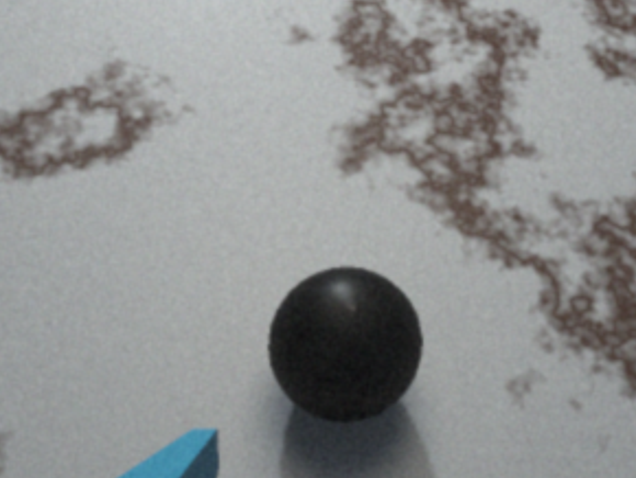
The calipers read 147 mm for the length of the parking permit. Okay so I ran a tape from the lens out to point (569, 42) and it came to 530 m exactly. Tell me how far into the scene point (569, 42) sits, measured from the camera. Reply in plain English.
I think there's been a mix-up: it looks like 534 mm, not 530 m.

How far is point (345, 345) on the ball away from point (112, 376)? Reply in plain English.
Somewhere around 100 mm.

